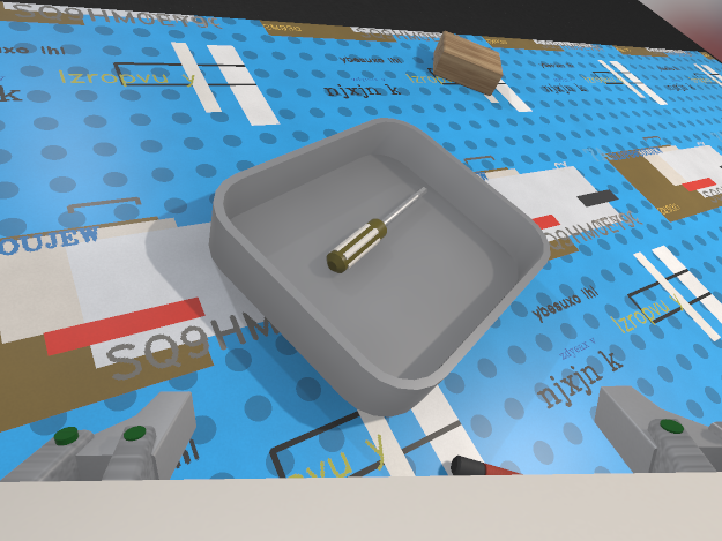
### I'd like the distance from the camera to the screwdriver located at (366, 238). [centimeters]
22.7

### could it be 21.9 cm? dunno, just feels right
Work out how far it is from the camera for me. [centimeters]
22.7

